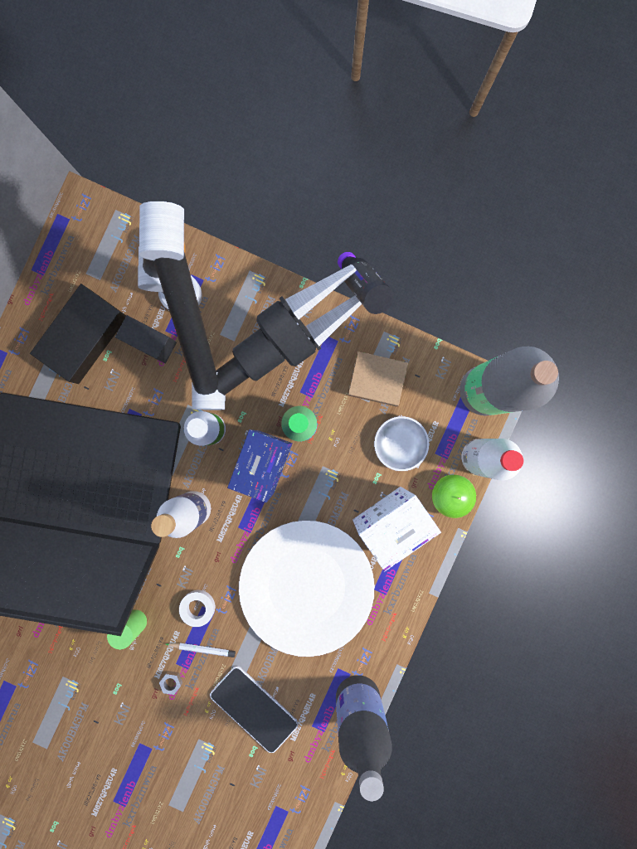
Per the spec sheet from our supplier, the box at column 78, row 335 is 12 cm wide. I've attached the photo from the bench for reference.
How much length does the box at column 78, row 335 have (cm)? 19 cm.
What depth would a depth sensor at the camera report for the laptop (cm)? 152 cm.
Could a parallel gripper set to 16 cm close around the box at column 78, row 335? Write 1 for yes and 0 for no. 1
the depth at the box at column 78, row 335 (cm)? 148 cm.
